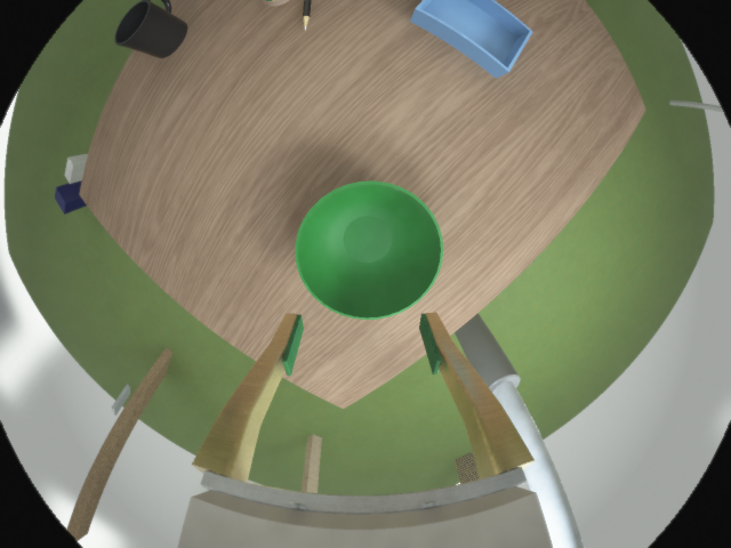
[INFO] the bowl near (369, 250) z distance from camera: 30.8 centimeters
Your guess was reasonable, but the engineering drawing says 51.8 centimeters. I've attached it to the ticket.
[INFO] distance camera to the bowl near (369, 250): 51.8 centimeters
